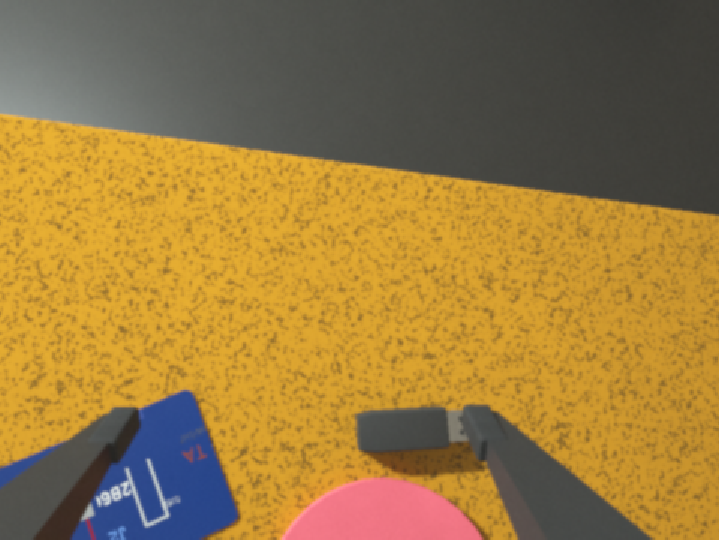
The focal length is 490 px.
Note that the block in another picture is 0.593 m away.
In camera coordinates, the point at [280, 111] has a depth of 1.068 m.
